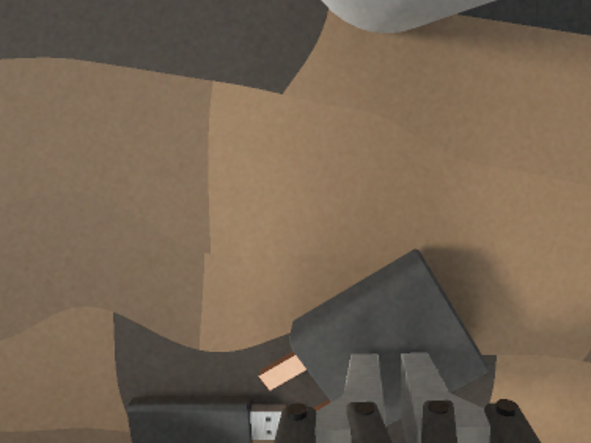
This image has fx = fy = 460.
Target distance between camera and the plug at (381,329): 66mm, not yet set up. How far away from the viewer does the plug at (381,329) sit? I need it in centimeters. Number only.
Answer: 13
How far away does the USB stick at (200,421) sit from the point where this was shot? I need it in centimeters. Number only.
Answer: 15.5
